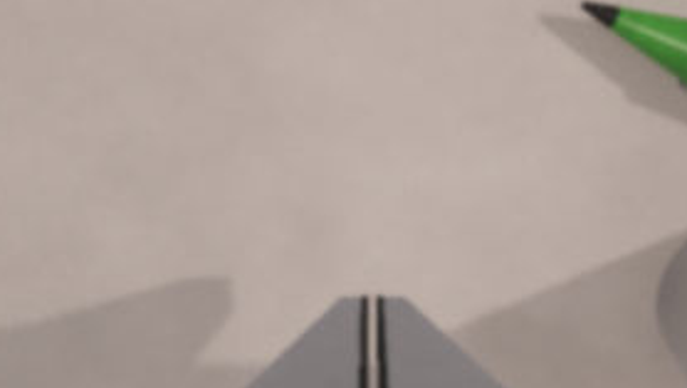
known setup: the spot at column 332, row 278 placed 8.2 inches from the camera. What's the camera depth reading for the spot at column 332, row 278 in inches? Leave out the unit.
8.2
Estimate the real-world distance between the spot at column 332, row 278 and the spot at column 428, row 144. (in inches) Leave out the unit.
2.2
